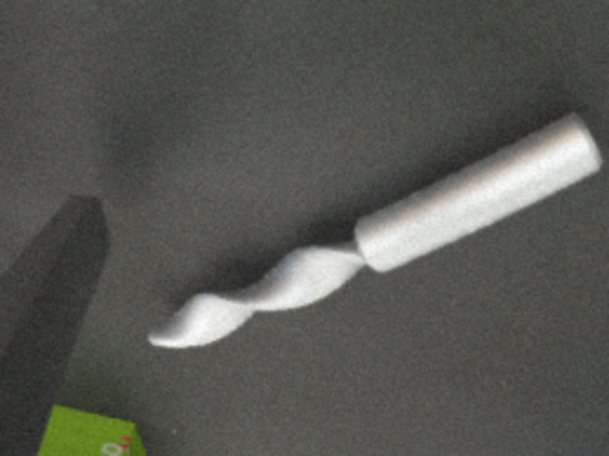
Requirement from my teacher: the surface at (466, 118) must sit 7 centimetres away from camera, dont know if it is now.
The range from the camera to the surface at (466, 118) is 8 centimetres.
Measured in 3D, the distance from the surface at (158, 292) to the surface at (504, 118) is 6 centimetres.
